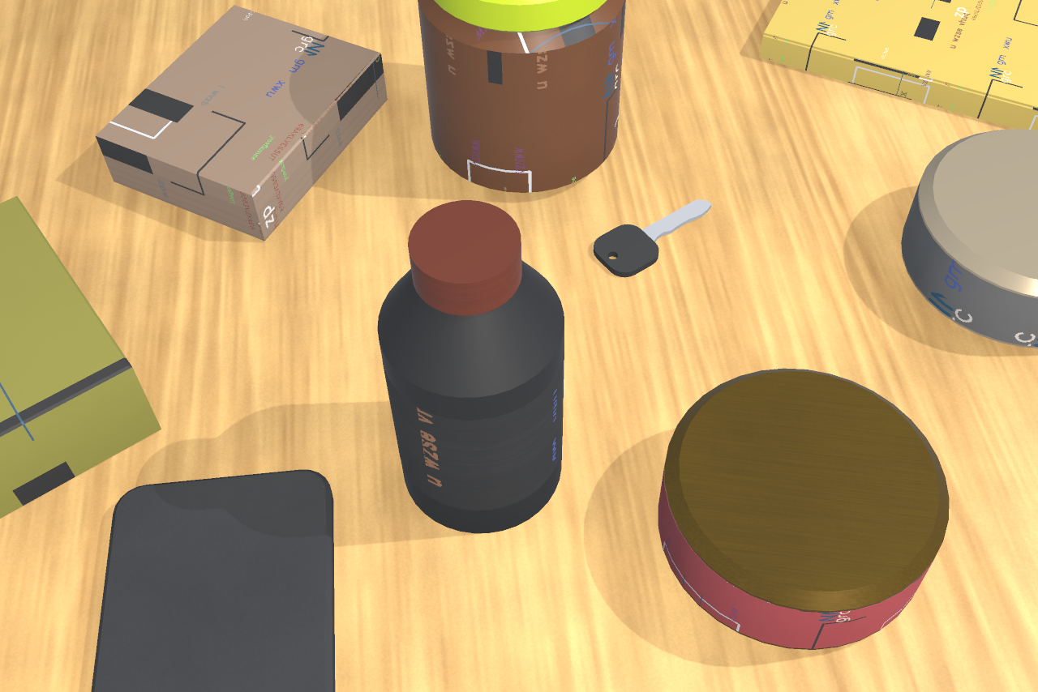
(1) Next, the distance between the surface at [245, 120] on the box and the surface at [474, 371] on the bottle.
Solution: 20.2 centimetres
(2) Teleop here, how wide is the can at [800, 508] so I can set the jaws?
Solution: 8.3 centimetres
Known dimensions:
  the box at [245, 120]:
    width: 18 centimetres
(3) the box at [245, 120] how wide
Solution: 18 centimetres
